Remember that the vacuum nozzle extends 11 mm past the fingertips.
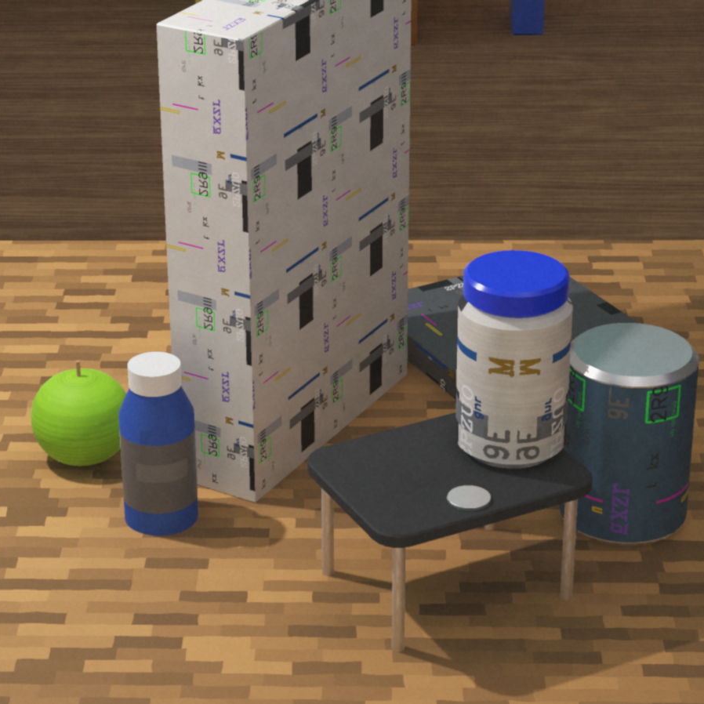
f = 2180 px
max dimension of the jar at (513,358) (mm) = 117
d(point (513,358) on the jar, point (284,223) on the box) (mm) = 179
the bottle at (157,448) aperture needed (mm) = 43
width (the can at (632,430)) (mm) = 71
